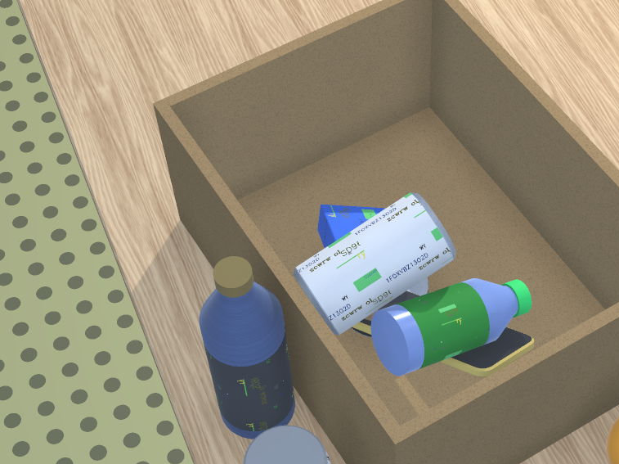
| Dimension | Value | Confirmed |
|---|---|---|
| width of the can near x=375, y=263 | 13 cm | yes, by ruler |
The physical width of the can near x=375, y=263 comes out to 13 cm.
